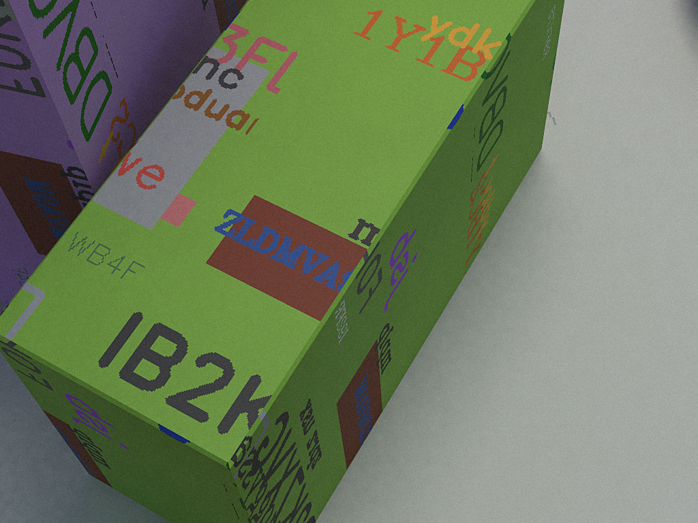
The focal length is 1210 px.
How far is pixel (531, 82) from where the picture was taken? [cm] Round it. approximately 32 cm
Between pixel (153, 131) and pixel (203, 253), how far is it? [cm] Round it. approximately 4 cm
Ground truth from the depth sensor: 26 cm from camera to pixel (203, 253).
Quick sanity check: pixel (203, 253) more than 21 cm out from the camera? yes
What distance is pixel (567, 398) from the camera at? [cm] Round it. approximately 34 cm
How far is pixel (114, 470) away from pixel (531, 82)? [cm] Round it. approximately 15 cm
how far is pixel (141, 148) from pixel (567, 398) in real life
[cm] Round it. approximately 14 cm
